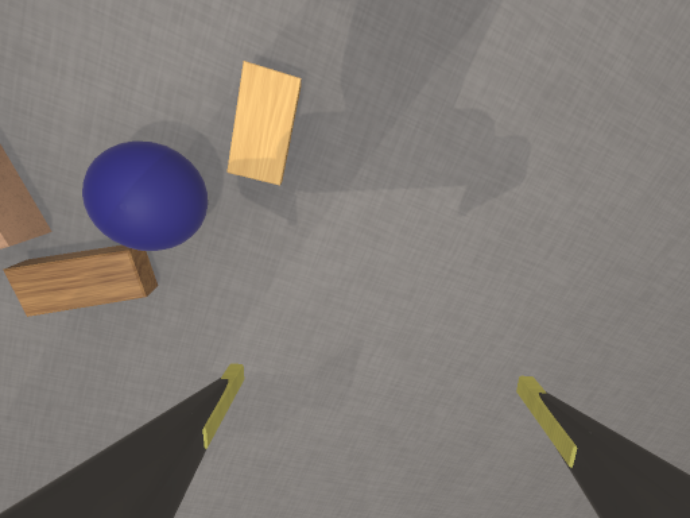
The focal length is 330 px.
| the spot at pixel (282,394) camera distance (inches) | 10.3 |
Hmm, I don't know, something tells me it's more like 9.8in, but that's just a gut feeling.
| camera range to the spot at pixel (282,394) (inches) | 10.3 |
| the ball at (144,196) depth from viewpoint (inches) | 6 |
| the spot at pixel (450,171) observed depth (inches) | 8.7 |
